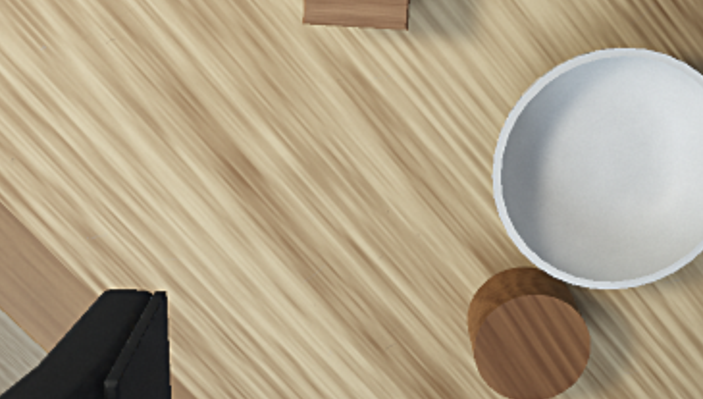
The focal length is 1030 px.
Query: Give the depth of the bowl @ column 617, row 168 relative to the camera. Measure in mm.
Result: 398 mm
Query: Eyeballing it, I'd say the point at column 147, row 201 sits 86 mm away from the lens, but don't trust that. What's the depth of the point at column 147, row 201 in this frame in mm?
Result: 408 mm
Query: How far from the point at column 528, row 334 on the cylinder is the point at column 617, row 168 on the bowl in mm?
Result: 73 mm
